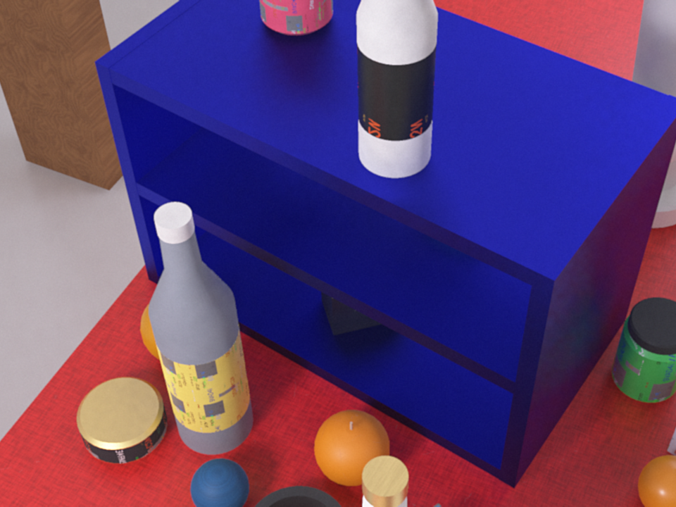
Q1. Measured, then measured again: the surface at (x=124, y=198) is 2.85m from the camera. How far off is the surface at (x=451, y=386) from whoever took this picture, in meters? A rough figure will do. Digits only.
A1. 1.36

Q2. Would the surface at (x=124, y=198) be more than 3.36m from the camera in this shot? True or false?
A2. False.

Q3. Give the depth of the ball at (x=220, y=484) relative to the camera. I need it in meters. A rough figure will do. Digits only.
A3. 1.23

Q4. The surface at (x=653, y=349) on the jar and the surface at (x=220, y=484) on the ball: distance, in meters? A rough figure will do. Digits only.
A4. 0.55

